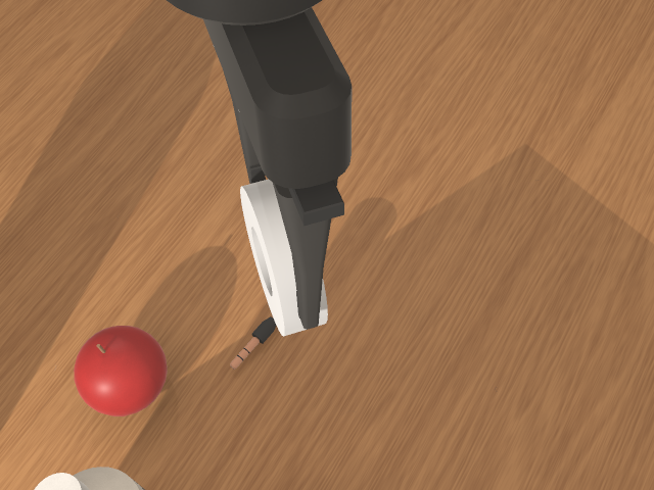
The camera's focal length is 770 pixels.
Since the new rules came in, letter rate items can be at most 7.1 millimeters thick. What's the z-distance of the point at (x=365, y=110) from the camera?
About 733 millimeters
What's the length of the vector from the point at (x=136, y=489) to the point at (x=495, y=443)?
About 242 millimeters
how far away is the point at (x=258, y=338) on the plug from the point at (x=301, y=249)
About 361 millimeters
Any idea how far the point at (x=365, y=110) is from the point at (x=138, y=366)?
About 330 millimeters
